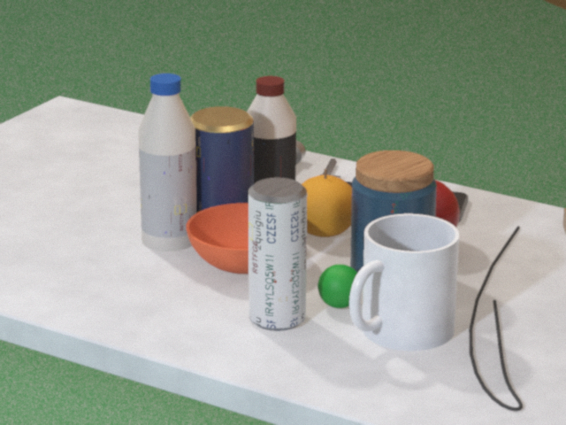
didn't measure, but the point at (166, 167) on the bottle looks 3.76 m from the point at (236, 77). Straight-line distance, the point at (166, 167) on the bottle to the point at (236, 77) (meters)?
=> 2.93
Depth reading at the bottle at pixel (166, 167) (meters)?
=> 1.75
